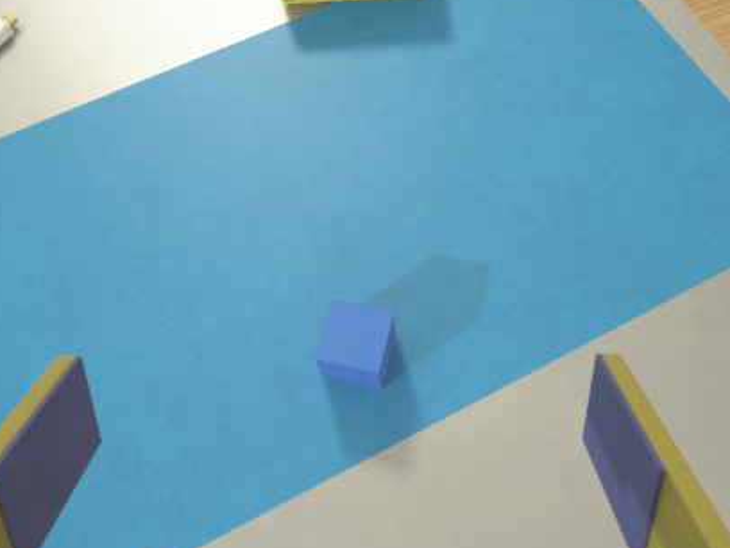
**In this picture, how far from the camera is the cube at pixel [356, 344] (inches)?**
I'd estimate 11 in.

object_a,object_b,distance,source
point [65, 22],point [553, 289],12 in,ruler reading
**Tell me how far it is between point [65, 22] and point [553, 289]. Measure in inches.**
12 in

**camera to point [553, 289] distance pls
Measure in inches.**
12 in.

